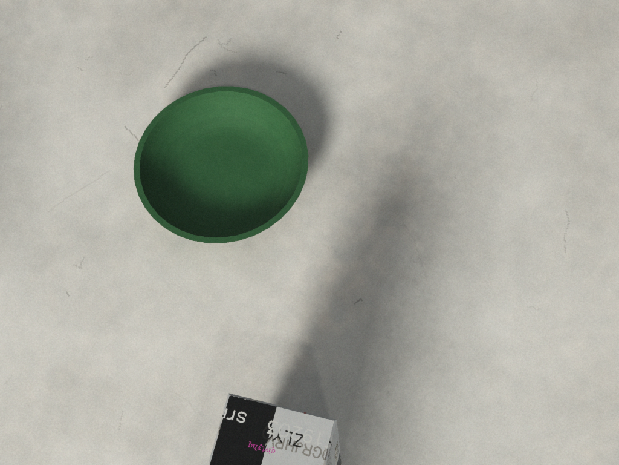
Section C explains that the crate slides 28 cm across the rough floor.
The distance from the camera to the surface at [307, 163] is 45.8 cm.
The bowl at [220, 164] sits 47.7 cm from the camera.
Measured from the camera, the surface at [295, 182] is 45.9 cm away.
